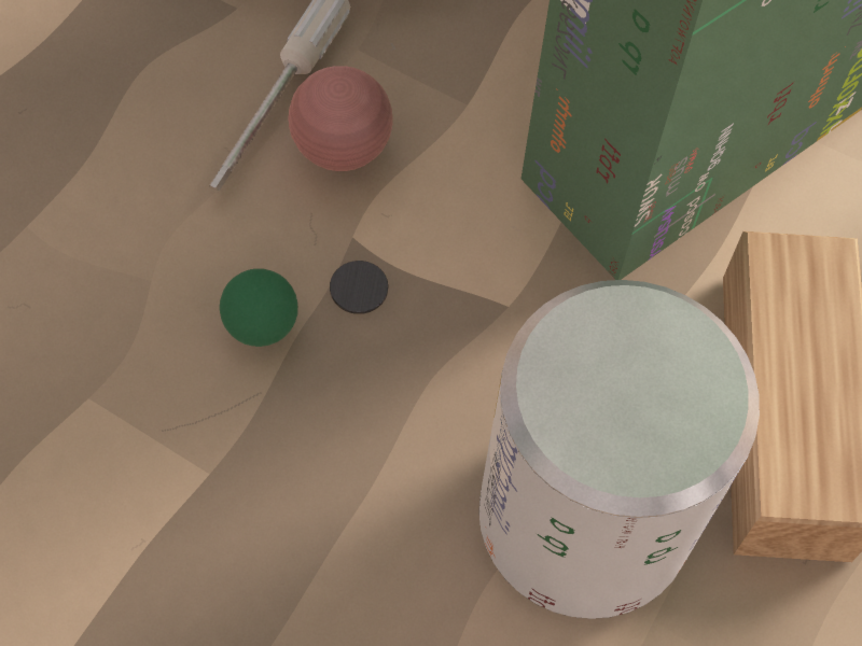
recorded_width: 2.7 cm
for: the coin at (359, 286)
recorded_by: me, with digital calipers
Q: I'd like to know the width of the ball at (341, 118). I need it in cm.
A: 4.9 cm.
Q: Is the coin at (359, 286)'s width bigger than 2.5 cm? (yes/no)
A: Yes.
